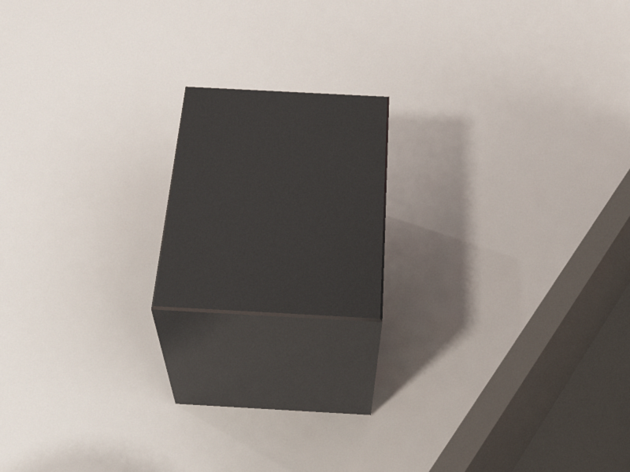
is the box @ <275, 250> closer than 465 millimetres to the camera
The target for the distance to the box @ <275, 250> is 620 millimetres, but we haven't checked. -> Yes.
